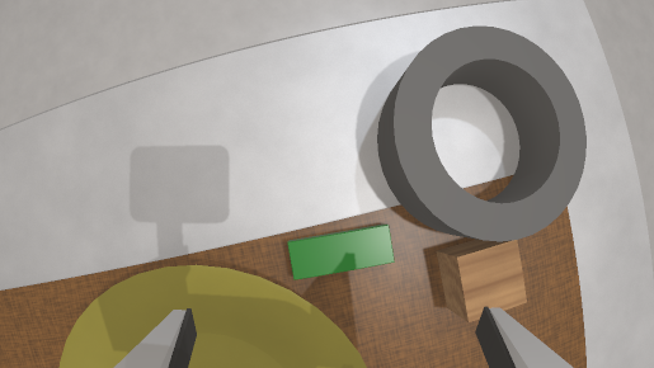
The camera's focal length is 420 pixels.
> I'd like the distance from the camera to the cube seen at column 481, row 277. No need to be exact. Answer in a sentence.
That's 21 centimeters.
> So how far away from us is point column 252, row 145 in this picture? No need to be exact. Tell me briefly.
About 25 centimeters from the camera.
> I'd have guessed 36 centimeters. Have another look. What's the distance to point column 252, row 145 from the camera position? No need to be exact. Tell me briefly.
About 25 centimeters from the camera.
